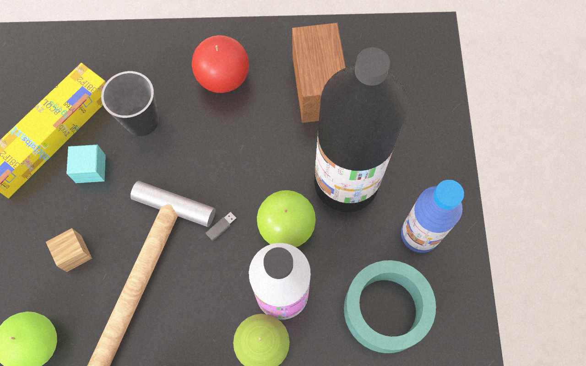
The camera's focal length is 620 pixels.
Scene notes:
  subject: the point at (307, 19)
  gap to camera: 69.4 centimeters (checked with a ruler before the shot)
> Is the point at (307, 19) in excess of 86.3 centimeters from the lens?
No
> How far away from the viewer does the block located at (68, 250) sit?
Around 57.8 centimeters
